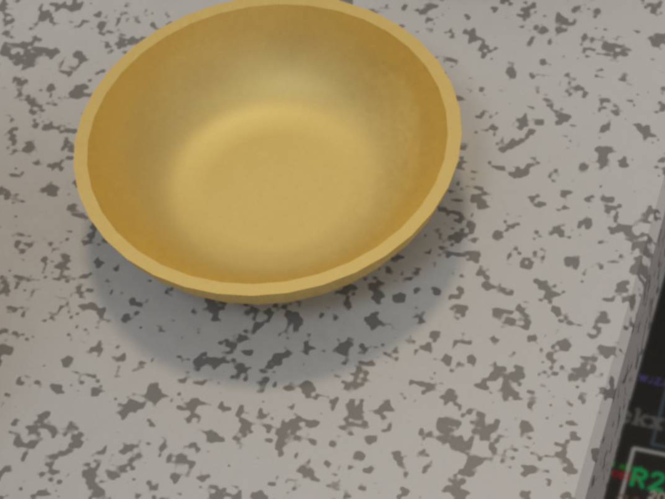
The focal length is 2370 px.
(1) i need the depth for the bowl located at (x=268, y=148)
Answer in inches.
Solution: 21.3 inches
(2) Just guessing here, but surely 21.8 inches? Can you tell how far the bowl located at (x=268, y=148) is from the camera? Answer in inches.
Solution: 21.3 inches
